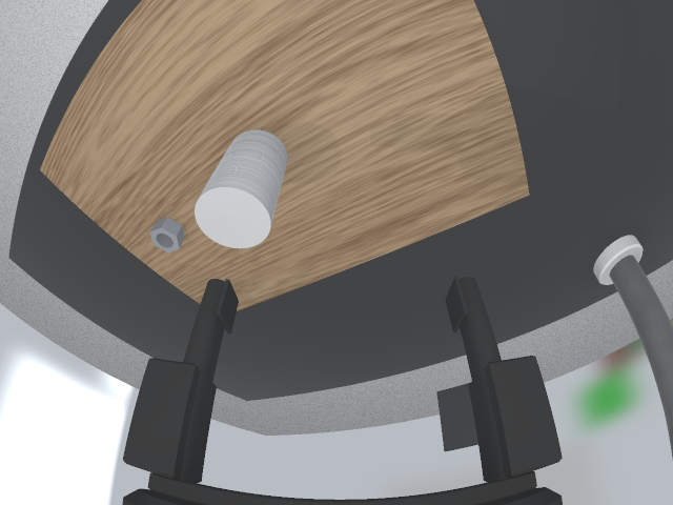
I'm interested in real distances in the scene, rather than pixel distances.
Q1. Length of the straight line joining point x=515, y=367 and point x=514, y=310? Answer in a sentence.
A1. In the real scene, point x=515, y=367 and point x=514, y=310 are separated by 393 millimeters, point to point.

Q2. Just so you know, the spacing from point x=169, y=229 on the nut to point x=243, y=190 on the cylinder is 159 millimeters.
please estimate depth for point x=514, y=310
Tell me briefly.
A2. The camera sees point x=514, y=310 at a depth of 411 millimeters.

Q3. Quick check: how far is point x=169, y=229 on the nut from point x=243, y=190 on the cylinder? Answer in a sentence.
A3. The straight-line distance between point x=169, y=229 on the nut and point x=243, y=190 on the cylinder is 159 millimeters.

